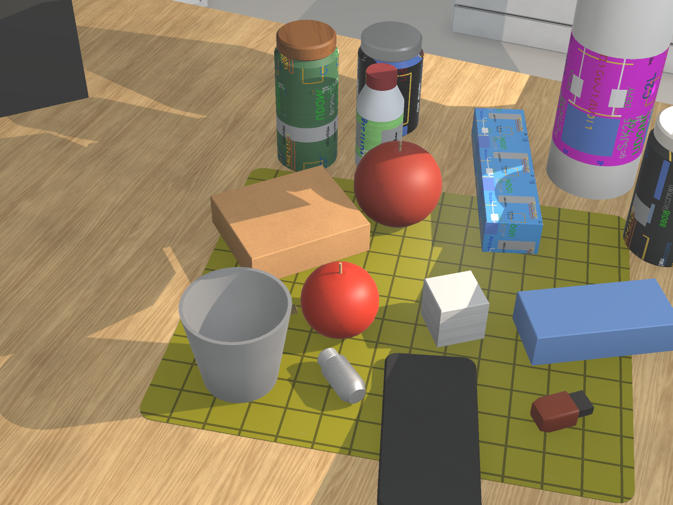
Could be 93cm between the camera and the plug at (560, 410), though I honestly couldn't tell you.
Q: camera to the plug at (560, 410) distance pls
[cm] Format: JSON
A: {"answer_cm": 73.5}
